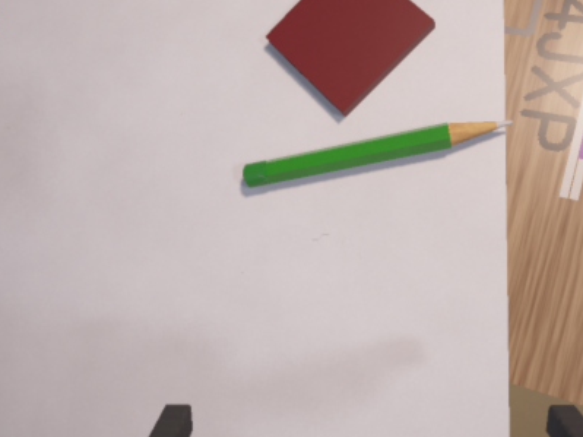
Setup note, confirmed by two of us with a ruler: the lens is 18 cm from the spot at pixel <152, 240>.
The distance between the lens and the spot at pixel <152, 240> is 18 cm.
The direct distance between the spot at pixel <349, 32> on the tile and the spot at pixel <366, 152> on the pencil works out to 4.3 cm.
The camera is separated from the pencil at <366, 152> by 15.1 cm.
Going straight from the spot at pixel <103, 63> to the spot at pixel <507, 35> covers 15.1 cm.
